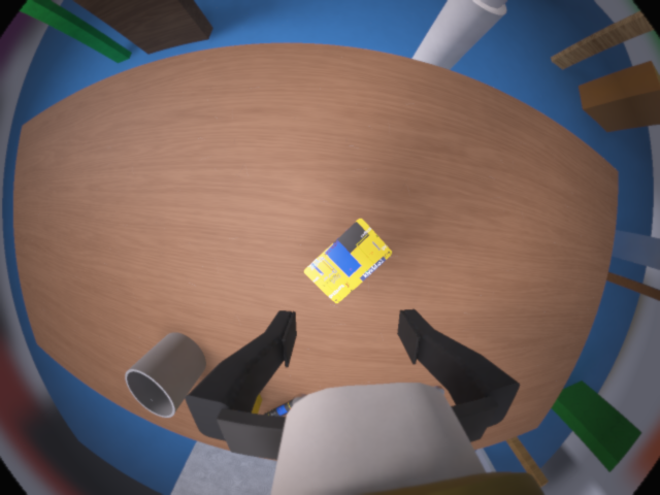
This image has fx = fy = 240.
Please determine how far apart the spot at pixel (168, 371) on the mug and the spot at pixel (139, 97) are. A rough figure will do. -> Taking depth into account, the spot at pixel (168, 371) on the mug and the spot at pixel (139, 97) are 37 cm apart.
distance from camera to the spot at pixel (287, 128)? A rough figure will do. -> The spot at pixel (287, 128) sits 24 cm from the camera.
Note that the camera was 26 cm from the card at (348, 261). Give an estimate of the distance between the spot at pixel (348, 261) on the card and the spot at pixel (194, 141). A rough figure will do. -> The vector from the spot at pixel (348, 261) on the card to the spot at pixel (194, 141) has a length of 23 cm.
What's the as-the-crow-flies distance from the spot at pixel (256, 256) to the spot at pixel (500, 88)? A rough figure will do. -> Going straight from the spot at pixel (256, 256) to the spot at pixel (500, 88) covers 159 cm.
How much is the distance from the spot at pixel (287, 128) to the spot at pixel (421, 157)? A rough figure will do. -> Measured in 3D, the distance from the spot at pixel (287, 128) to the spot at pixel (421, 157) is 15 cm.
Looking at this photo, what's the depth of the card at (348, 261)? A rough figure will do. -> The card at (348, 261) sits 26 cm from the camera.
